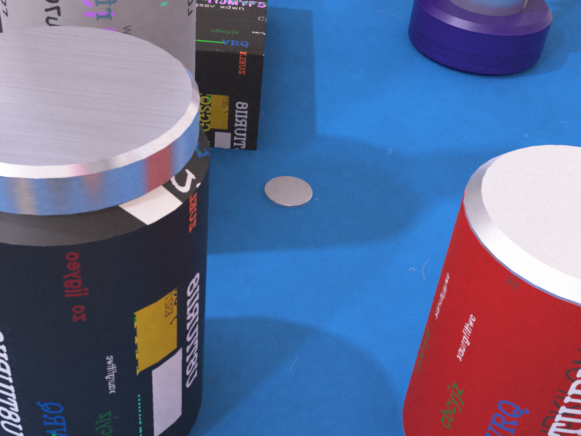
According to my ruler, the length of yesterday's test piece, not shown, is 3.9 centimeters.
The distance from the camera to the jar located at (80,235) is 19.4 centimeters.
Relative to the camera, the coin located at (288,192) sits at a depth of 40 centimeters.
